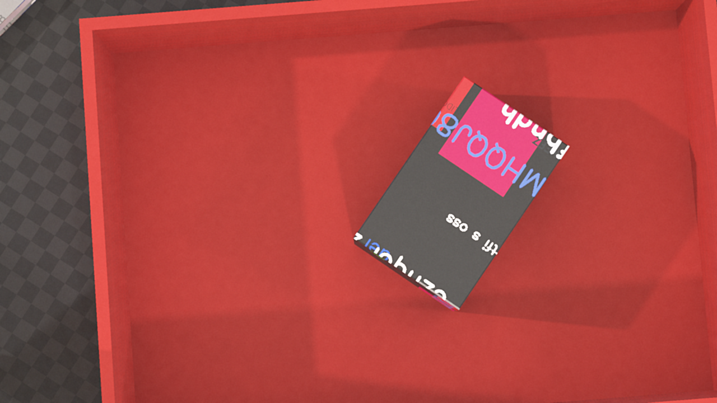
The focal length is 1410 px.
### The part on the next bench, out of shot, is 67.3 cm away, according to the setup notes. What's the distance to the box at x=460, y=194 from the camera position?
84.2 cm

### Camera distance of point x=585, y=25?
91.4 cm

